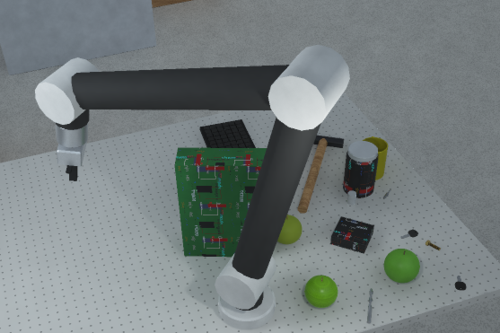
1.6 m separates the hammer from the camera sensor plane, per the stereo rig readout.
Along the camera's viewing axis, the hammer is 1.6 m out.
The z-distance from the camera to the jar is 1.5 m.
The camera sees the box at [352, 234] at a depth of 1.4 m.
